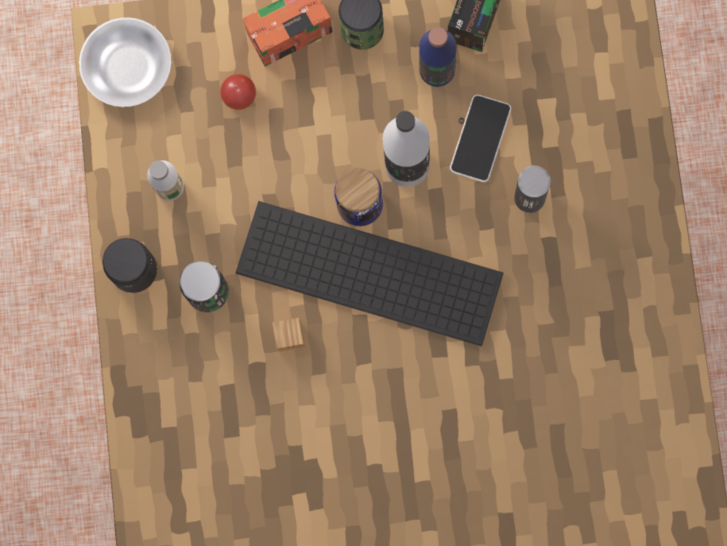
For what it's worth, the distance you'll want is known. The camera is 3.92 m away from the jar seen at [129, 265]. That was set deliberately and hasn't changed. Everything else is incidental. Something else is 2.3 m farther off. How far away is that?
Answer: 6.22 m
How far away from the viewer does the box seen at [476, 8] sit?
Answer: roughly 4.01 m
